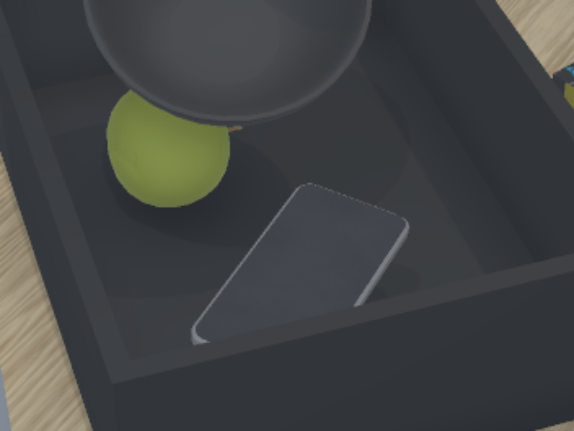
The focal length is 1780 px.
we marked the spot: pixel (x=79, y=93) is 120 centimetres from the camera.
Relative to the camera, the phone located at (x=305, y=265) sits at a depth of 99.8 centimetres.
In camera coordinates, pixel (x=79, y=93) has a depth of 120 centimetres.
